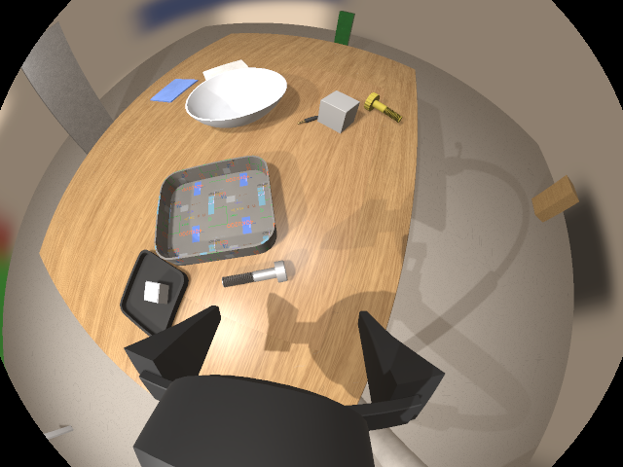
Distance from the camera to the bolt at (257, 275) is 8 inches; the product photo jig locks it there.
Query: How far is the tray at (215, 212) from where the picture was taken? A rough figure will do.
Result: roughly 9 inches
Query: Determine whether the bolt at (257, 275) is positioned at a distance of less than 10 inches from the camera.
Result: yes
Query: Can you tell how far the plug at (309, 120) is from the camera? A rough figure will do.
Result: roughly 12 inches
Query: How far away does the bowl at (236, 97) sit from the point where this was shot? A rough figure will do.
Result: roughly 12 inches
